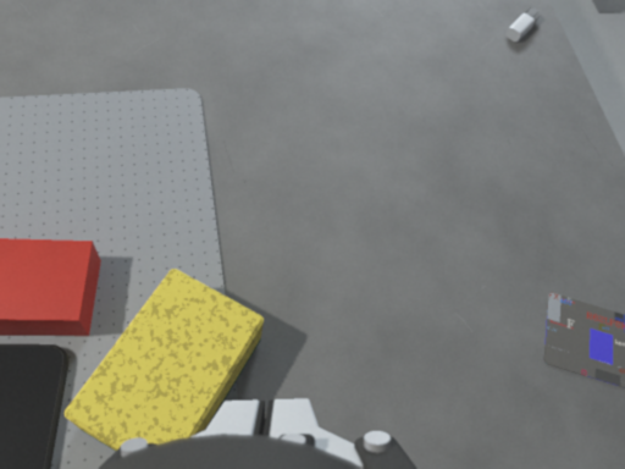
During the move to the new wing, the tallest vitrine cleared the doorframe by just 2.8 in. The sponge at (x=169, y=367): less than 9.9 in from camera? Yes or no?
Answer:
No
